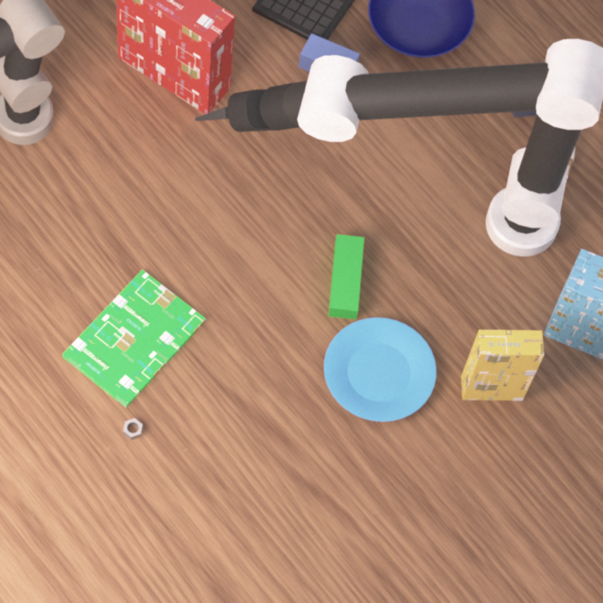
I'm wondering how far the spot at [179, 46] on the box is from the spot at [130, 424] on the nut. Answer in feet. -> Around 1.9 ft
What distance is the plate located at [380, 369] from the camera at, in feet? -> Around 9.3 ft
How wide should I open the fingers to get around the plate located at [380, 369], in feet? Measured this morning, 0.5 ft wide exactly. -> 0.5 ft
